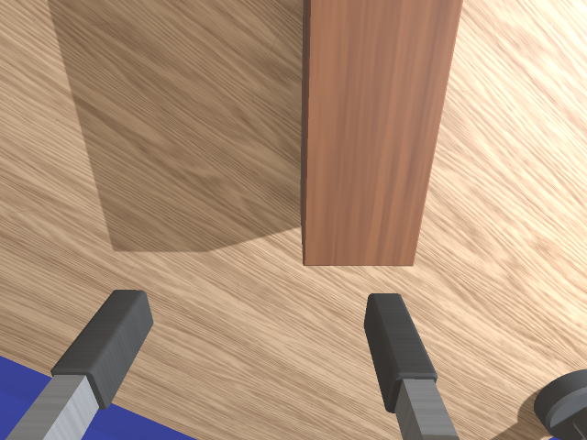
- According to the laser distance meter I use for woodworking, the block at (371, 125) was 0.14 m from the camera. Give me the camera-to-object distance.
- 0.14 m
